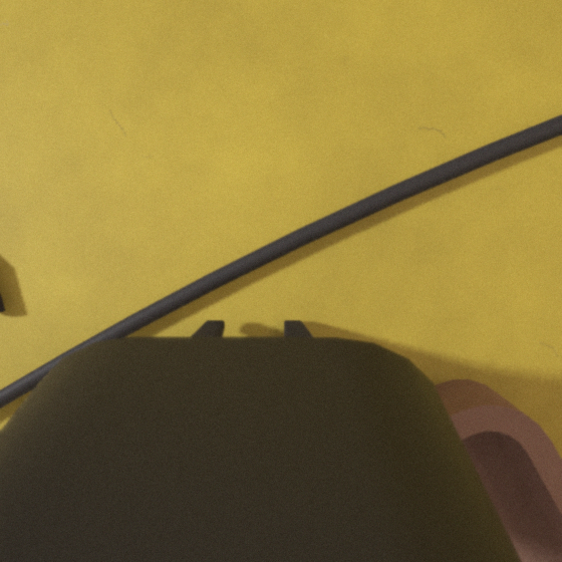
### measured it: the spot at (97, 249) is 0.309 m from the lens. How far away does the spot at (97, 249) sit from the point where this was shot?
0.309 m

